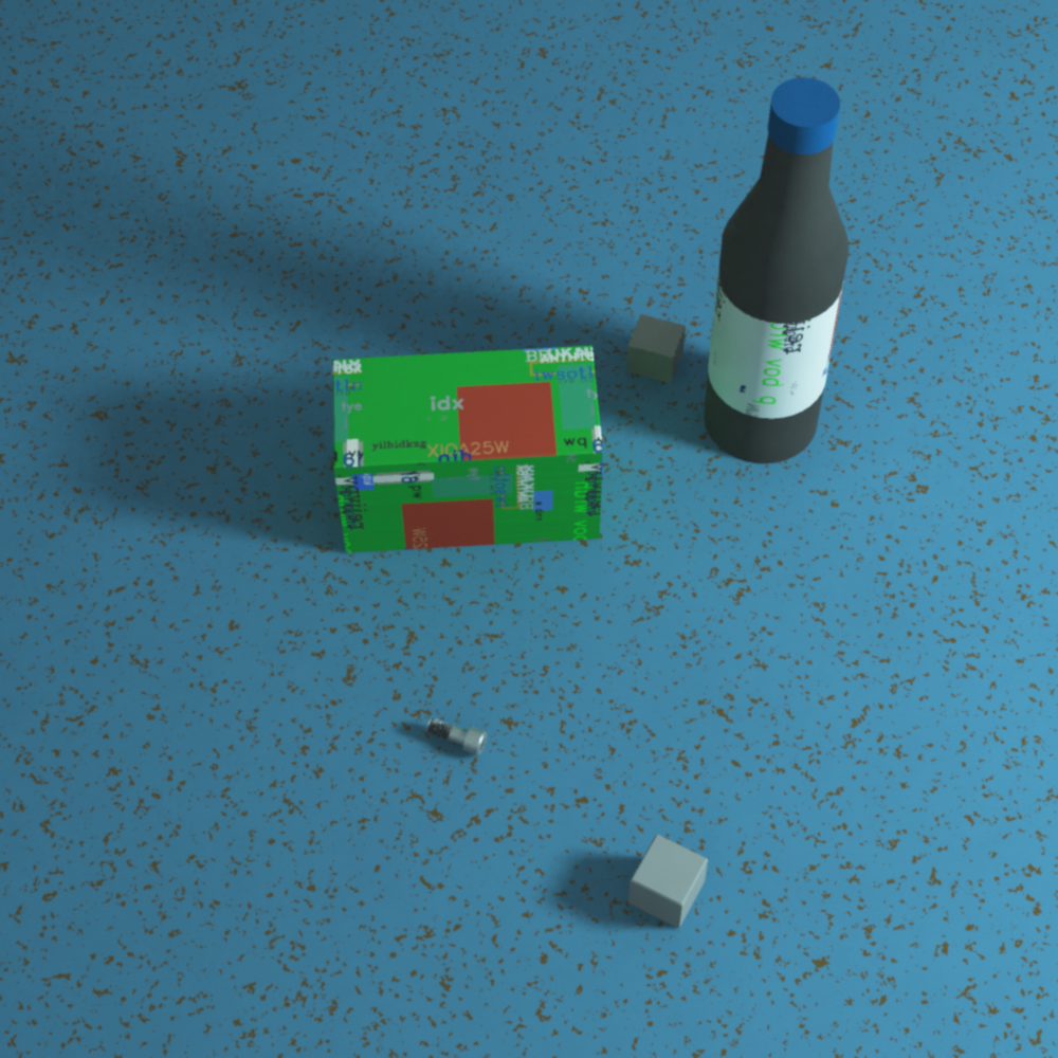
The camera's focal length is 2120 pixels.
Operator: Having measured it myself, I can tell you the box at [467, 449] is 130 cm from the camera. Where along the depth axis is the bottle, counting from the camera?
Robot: 126.3 cm.
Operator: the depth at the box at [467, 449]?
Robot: 130 cm.
